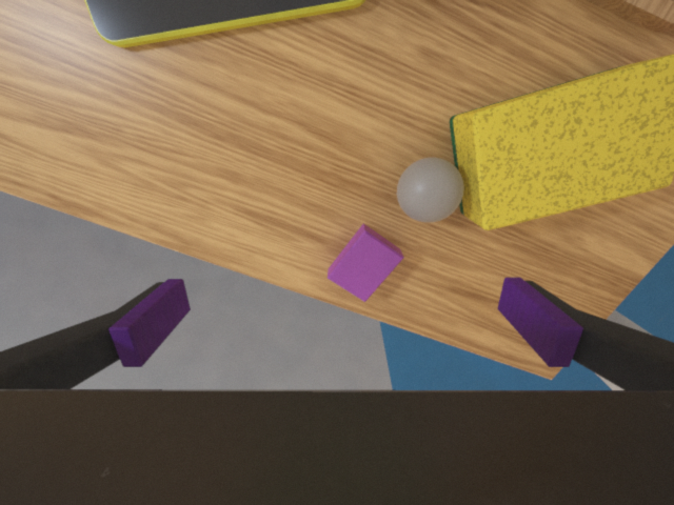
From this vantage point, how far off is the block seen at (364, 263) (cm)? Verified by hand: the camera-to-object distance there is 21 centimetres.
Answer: 21 centimetres, as you mentioned.
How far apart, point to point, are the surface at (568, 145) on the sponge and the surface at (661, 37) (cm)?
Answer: It comes to 9.6 centimetres.
